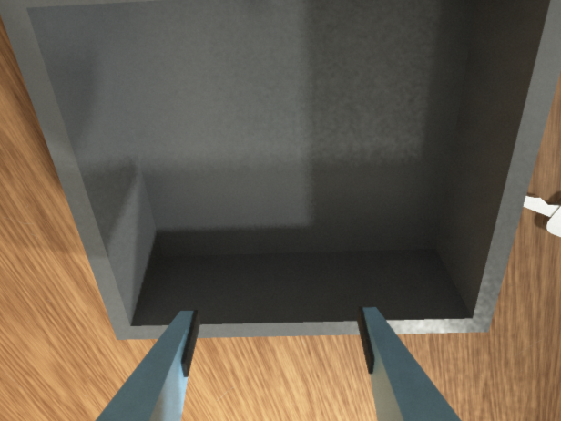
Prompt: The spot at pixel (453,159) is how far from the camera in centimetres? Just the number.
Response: 18

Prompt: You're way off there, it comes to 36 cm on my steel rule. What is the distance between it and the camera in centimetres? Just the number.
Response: 36

